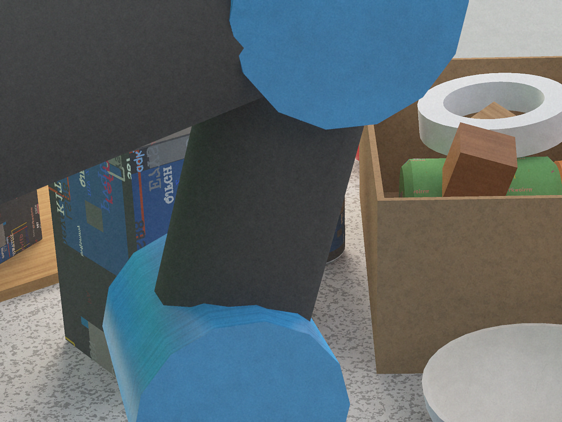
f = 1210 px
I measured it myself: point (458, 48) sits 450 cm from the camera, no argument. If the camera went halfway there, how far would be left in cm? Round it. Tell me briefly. That comes to 225 cm.
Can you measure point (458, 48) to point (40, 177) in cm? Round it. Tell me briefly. 409 cm
